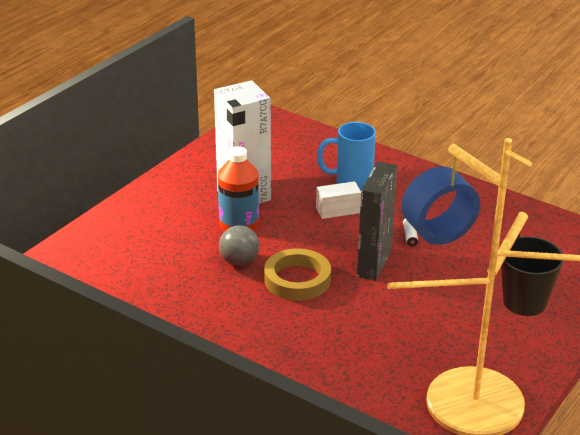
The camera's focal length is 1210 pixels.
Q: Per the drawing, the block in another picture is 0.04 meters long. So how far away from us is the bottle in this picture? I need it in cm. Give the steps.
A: Actual size ≈ 13.7 cm
Edge pixels: (238, 146), (238, 225)
Apparent size = 225 - 146 = 79 px
Depth = focal length · actual size / apparent size = 1210 · 13.7 / 79 = 209.8 cm
